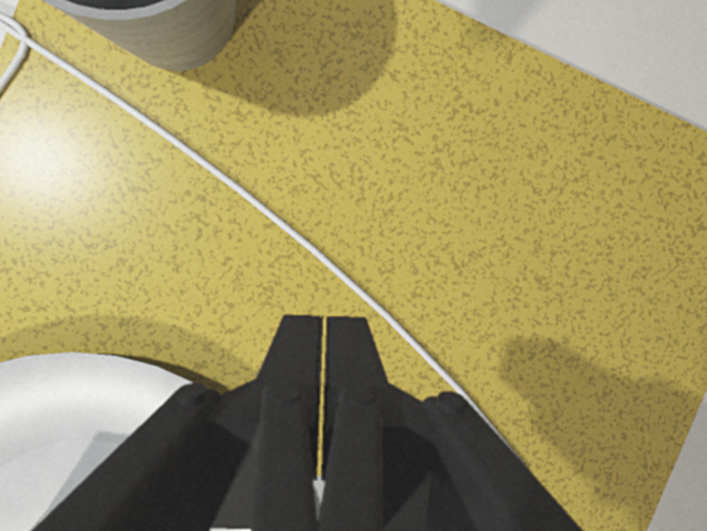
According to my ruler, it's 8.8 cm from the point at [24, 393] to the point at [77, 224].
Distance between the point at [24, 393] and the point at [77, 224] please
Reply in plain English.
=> 8.8 cm
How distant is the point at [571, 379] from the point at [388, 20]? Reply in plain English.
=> 23 cm
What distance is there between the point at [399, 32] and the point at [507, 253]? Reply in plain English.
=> 13.7 cm
